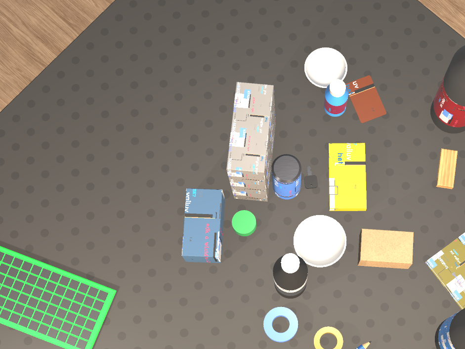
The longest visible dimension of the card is 8 cm.
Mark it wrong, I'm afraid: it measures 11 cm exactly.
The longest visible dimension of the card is 11 cm.
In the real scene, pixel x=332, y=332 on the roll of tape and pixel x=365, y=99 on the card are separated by 60 cm, point to point.
